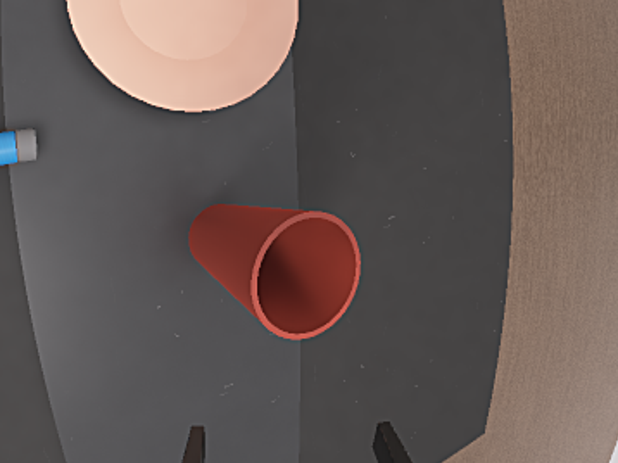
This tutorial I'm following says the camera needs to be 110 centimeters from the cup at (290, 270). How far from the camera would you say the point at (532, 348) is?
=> ~212.1 centimeters
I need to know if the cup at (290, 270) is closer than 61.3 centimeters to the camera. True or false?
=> True
